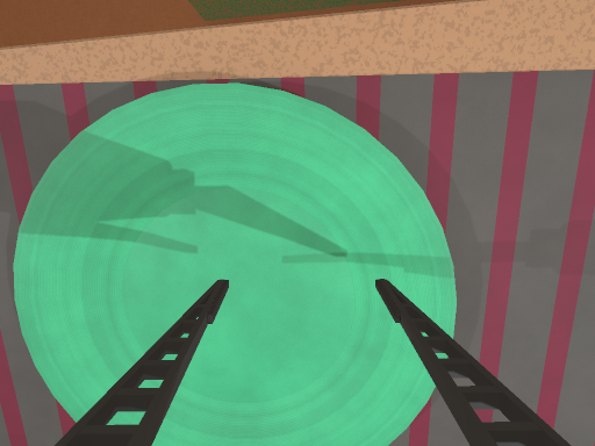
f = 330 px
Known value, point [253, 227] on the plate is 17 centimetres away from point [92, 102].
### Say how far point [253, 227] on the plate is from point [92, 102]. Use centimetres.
17 centimetres

